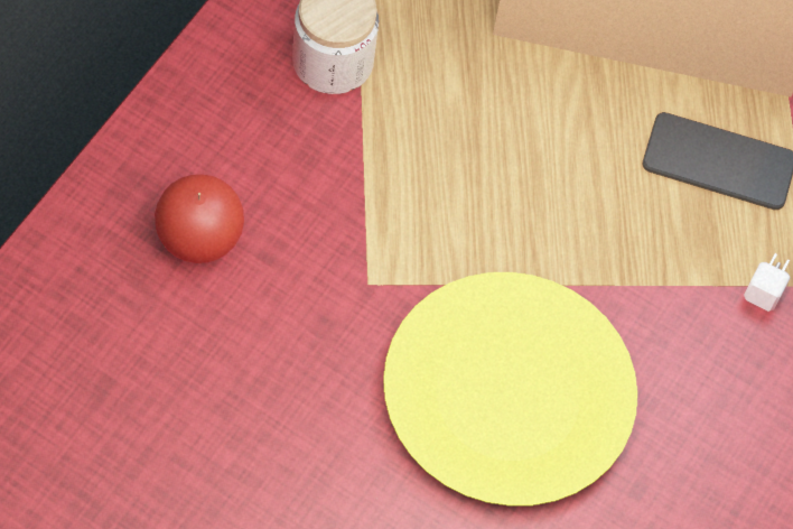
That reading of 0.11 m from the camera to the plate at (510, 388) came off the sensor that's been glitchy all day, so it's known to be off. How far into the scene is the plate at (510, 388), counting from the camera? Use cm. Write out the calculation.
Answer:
True size ≈ 22.9 cm
Opposite edges: (397, 332), (624, 445)
Apparent size = √((624 − 397)² + (445 − 332)²) = 254 px
Focal length ≈ 2240 px
Depth = focal length × true size ÷ apparent size = 2240 × 22.9 ÷ 254 = 202.0 cm
